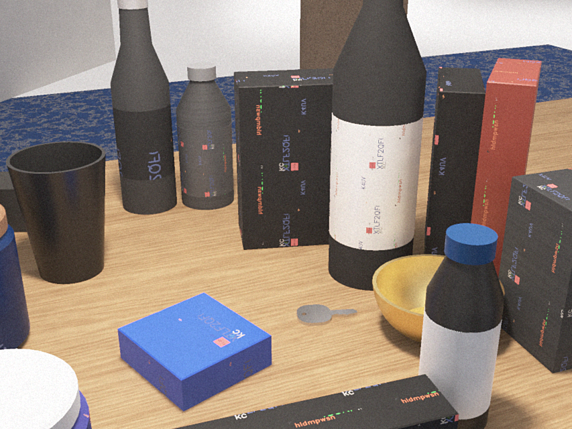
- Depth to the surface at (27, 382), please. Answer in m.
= 0.362
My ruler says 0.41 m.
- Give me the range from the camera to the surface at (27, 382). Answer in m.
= 0.41
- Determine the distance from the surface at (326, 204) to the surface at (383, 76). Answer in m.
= 0.197
